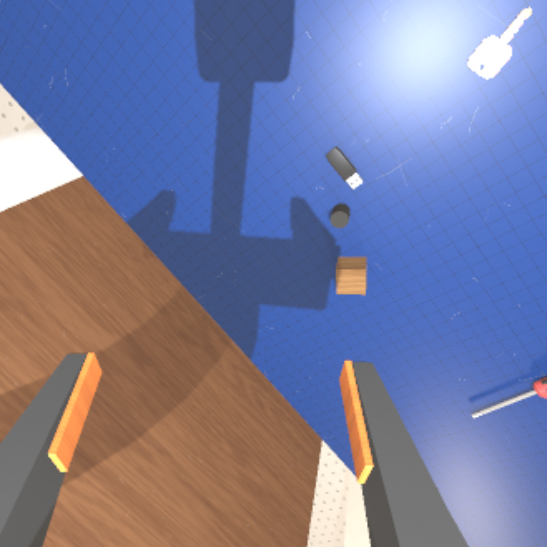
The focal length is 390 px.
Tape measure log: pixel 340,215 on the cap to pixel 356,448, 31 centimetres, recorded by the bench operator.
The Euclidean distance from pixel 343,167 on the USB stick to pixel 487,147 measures 12.2 centimetres.
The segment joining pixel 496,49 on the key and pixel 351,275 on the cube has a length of 21.8 centimetres.
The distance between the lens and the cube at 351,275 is 41.2 centimetres.
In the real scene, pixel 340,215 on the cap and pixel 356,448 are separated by 31 centimetres, point to point.
